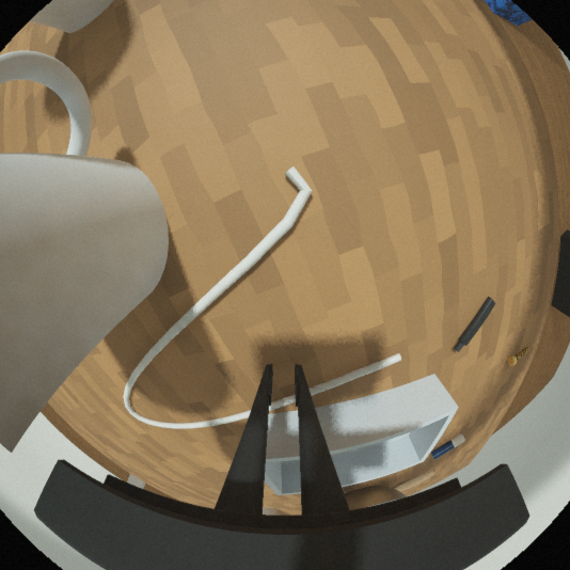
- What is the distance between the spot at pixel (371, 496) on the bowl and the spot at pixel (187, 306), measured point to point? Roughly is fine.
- 35 centimetres
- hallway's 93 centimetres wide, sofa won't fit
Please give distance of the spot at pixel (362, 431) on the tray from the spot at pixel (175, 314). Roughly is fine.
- 13 centimetres
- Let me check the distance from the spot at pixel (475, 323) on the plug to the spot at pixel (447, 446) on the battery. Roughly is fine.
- 23 centimetres
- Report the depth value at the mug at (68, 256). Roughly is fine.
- 4 centimetres
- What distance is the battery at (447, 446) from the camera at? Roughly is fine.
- 19 centimetres
